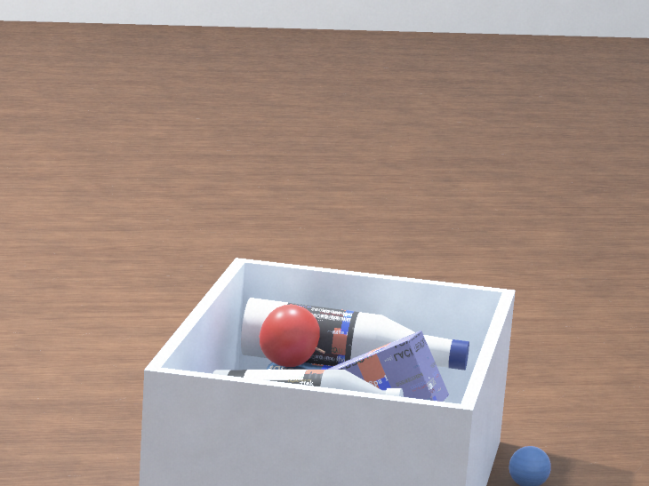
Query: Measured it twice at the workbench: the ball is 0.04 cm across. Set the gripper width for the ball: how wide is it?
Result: That 0.04 cm doesn't fit this picture. I'd estimate 0.04 m.
